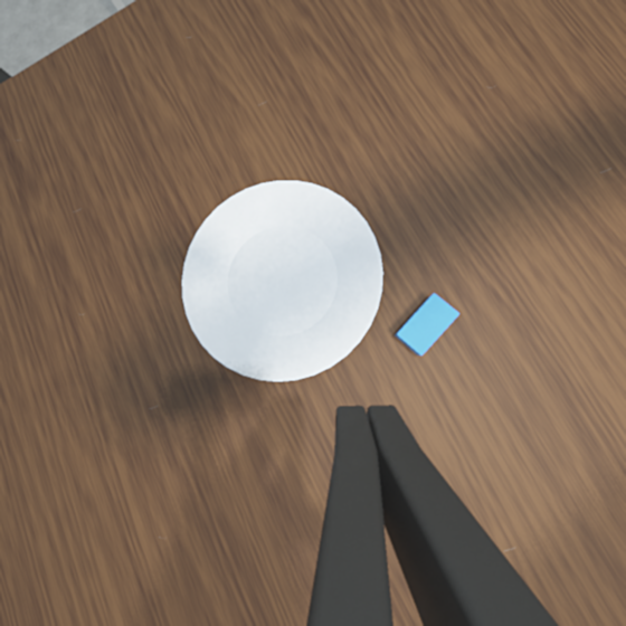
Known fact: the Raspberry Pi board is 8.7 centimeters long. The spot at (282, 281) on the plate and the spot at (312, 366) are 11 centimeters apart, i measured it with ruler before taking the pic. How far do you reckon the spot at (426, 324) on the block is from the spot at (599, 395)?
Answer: around 19.1 centimeters
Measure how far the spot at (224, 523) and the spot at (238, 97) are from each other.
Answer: around 54.2 centimeters
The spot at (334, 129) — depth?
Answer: around 40.7 centimeters
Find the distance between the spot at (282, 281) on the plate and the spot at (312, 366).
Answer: 11 centimeters
